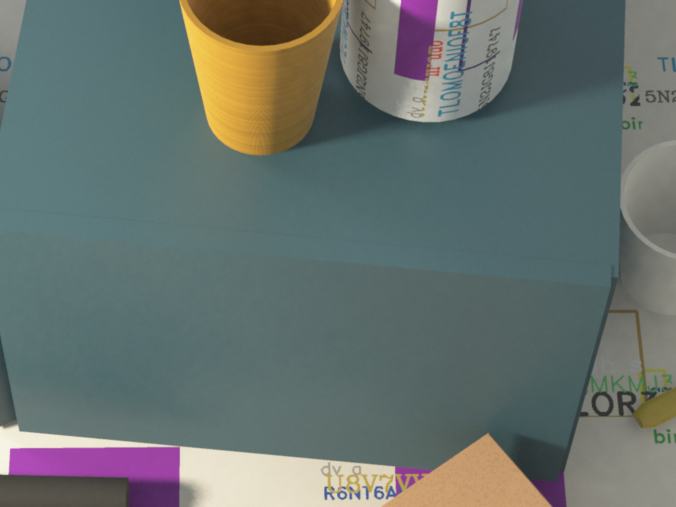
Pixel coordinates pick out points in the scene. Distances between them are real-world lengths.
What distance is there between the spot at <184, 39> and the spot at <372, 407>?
It's about 0.219 metres.
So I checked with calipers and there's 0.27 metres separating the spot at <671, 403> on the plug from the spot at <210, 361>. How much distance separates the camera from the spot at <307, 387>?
1.144 metres.
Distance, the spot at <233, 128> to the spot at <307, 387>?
0.165 metres
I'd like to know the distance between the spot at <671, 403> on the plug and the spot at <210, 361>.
No need to estimate: it's 0.27 metres.
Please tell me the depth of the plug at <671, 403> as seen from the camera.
Depth: 1.229 metres.
